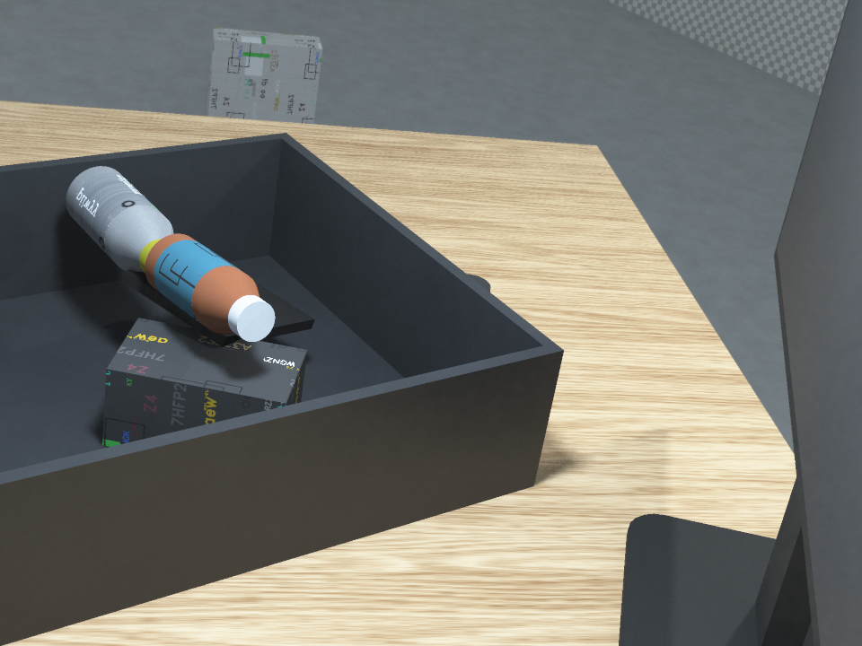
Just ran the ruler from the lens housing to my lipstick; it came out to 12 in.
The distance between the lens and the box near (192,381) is 41 in.
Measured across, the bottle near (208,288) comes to 2 in.
